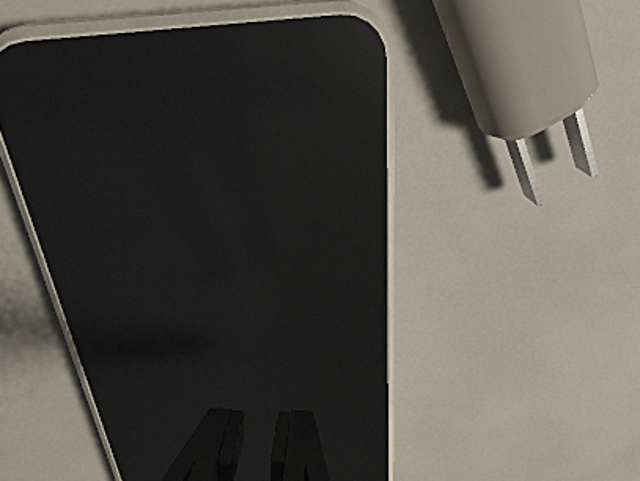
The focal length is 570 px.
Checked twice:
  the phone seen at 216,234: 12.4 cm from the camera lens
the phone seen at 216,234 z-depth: 12.4 cm
